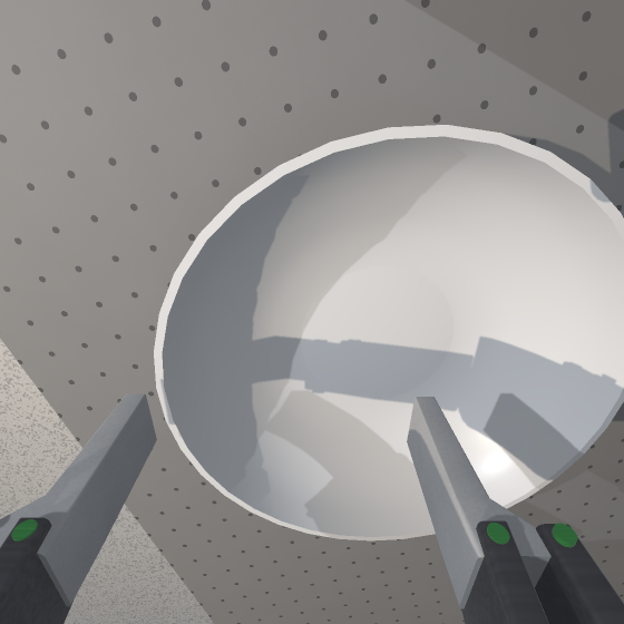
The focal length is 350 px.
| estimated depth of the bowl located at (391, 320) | 17.3 cm |
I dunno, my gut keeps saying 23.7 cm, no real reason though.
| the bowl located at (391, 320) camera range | 17.3 cm |
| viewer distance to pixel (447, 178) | 12.6 cm |
